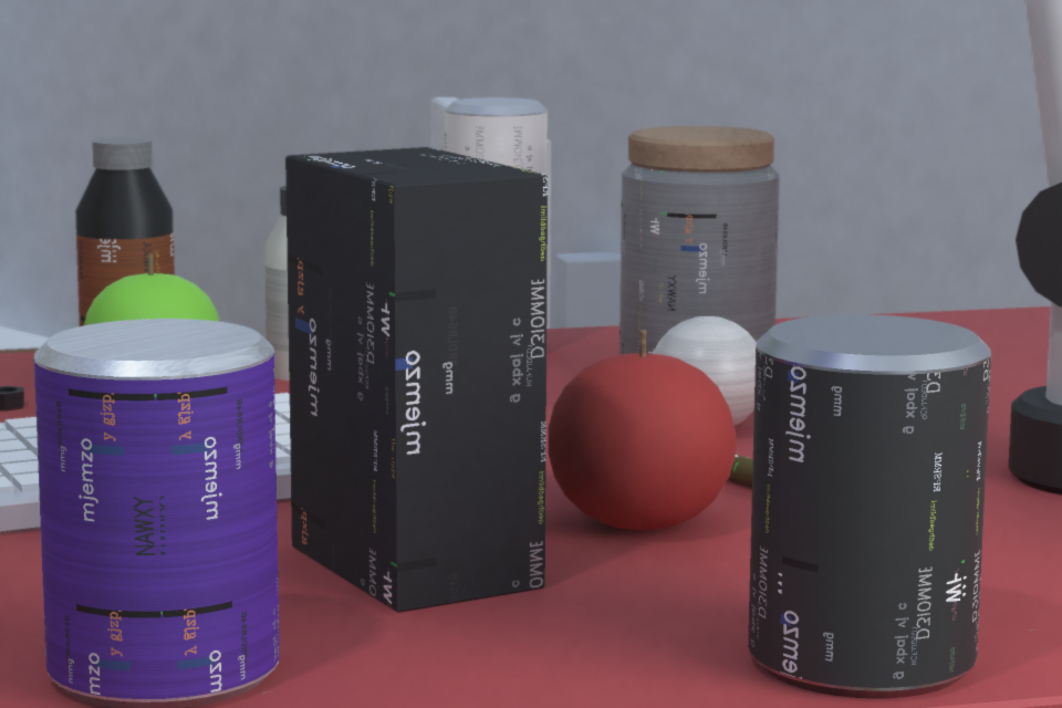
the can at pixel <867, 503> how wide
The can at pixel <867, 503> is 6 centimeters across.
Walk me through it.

True size = 6.0 cm (given)
So the width is 6.0 cm.
